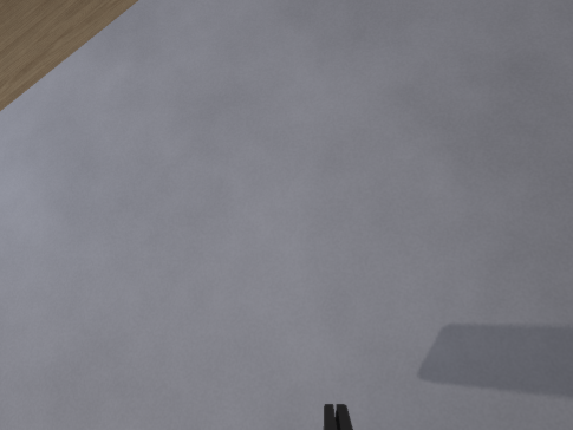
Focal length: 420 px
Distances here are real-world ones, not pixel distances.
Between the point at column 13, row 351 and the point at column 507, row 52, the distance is 19 cm.
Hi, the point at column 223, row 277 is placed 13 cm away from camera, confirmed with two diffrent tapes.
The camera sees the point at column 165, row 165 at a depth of 15 cm.
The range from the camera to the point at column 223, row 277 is 13 cm.
